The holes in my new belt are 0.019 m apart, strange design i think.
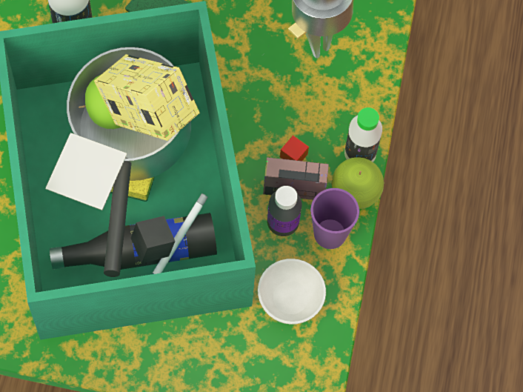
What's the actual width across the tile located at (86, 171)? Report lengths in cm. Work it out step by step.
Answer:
Distance ~ 214.0 cm
Endpoints: (58, 159), (113, 182)
Apparent span = sqrt((113 - 58)**2 + (182 - 159)**2) = 60 px
Focal length ~ 1560 px
True span = distance * apparent span / focal length = 214.0 * 60 / 1560 = 8.2 cm
